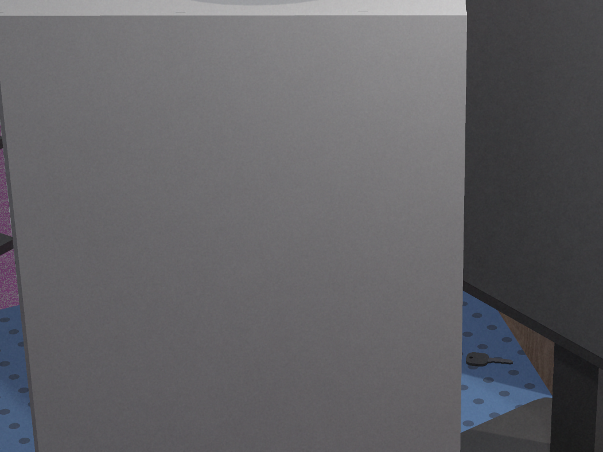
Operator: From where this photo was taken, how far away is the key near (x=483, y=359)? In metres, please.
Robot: 1.835
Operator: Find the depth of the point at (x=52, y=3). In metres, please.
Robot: 1.213
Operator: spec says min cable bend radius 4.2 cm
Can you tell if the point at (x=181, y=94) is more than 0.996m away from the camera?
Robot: yes
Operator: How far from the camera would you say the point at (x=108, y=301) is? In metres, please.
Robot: 1.28
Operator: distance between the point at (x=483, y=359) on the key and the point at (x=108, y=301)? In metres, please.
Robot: 0.644
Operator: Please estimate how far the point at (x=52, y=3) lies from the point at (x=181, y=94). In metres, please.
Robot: 0.104
